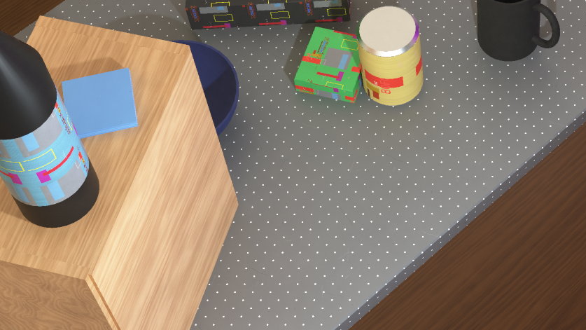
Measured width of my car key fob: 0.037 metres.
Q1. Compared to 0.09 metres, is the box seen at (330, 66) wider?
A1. no

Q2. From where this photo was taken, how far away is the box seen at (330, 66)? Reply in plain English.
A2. It's roughly 1.72 metres from the lens.

